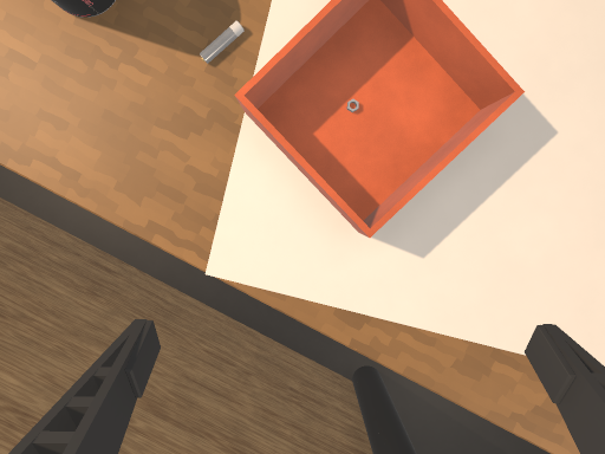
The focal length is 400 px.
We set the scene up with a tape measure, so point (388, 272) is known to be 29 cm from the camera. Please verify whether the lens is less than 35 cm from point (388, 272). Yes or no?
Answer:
Yes.
